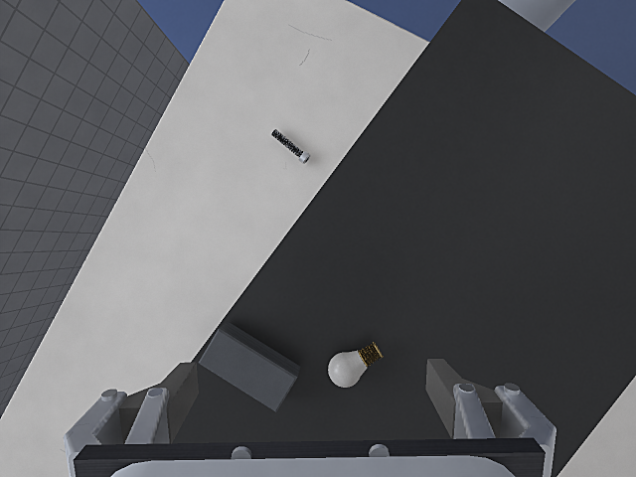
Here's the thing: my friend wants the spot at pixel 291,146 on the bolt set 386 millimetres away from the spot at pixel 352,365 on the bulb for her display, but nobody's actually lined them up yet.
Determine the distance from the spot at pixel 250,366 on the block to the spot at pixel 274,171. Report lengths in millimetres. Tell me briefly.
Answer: About 149 millimetres, straight-line.
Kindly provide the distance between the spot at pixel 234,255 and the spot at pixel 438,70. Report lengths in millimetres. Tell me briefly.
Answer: 217 millimetres
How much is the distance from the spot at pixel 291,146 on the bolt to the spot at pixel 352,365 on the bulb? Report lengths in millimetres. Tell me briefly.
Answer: Close to 170 millimetres.
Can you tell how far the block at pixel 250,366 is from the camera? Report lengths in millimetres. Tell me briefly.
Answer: Maybe 260 millimetres.
